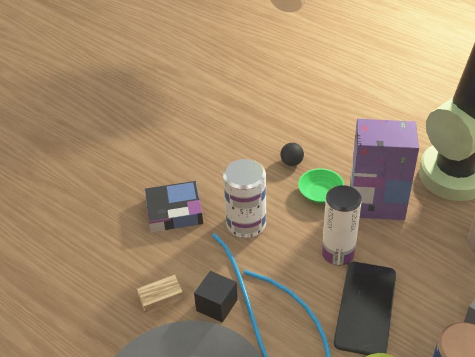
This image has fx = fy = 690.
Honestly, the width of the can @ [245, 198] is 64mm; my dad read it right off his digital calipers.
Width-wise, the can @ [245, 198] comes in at 64mm.
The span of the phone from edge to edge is 75mm.
